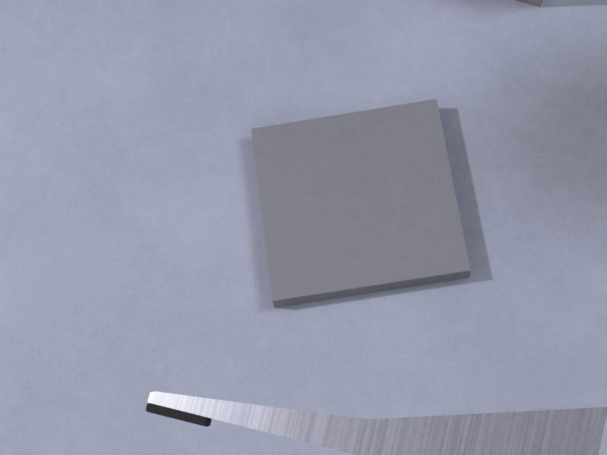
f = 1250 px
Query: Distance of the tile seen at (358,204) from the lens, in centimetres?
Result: I'd say 47.7 centimetres.
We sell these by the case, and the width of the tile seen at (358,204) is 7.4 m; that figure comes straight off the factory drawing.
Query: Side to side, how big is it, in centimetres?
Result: About 7.4 centimetres, going by the photo. Is 7.4 m a typo?
